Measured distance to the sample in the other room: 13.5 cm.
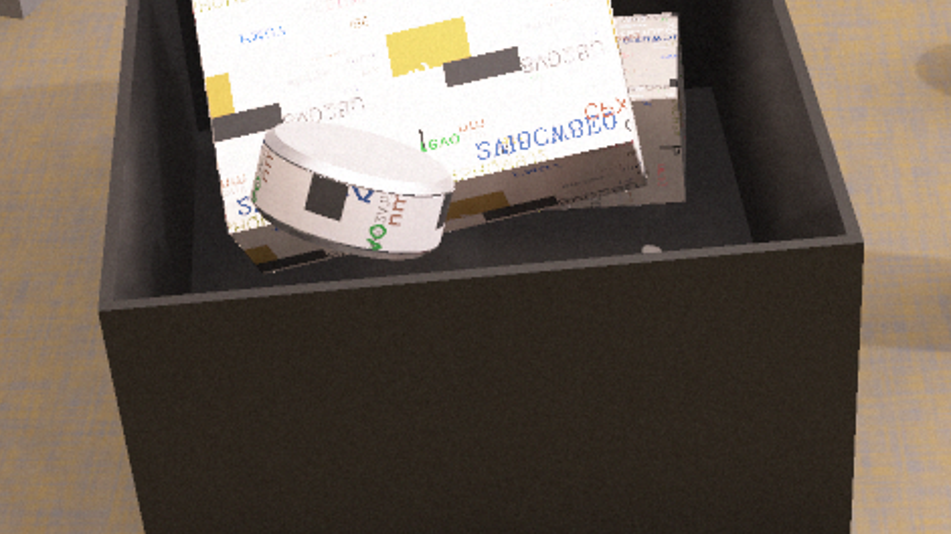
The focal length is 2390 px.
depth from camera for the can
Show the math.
True size ~ 8.2 cm
Edges: (258, 167), (446, 214)
Apparent size = sqrt((446 - 258)**2 + (214 - 167)**2) = 194 px
Distance = focal length * true size / apparent size = 2390 * 8.2 / 194 = 101.0 cm
